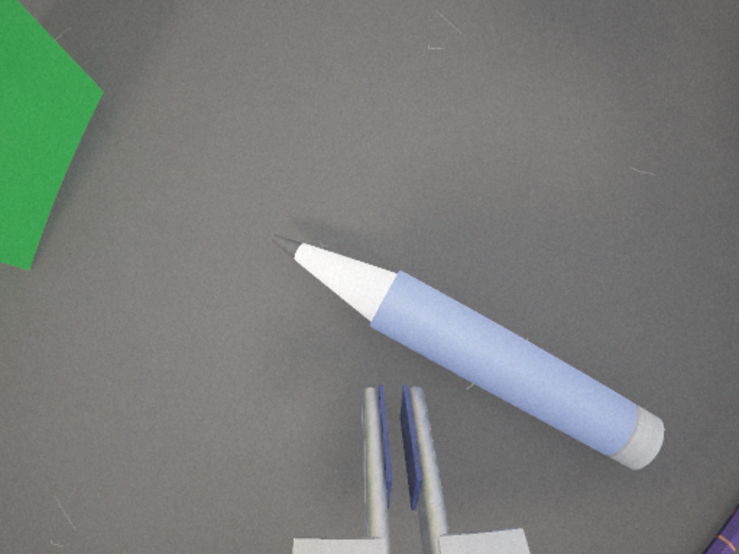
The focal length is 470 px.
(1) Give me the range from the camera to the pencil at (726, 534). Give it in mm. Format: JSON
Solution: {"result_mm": 90}
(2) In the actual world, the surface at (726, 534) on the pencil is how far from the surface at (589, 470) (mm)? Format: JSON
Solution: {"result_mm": 52}
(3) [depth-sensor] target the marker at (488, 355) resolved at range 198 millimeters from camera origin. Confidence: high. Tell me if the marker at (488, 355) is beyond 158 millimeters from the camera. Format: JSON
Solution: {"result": true}
